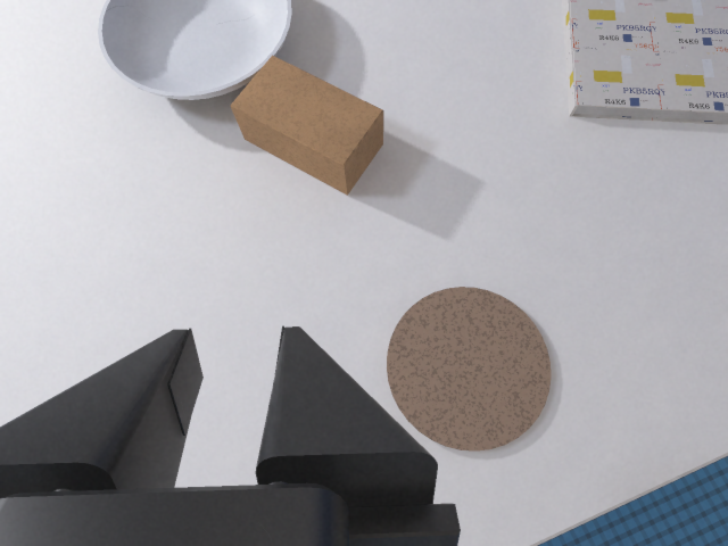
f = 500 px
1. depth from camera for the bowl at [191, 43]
about 39.1 cm
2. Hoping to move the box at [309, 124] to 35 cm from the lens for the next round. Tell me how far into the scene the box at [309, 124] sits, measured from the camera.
about 32.1 cm
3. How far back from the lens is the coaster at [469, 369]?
about 30.2 cm
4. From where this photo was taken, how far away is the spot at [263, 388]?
about 30.6 cm
